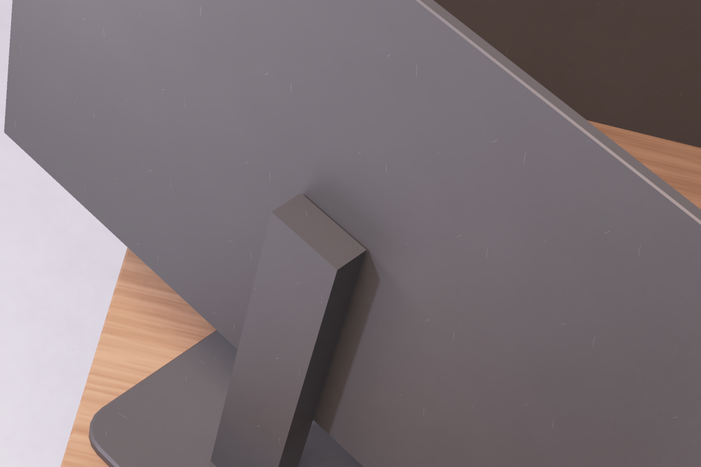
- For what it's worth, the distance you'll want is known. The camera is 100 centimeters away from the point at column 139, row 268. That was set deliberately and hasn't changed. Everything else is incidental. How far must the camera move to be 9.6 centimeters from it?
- Going by the figure you gave, it's 90.4 centimeters.
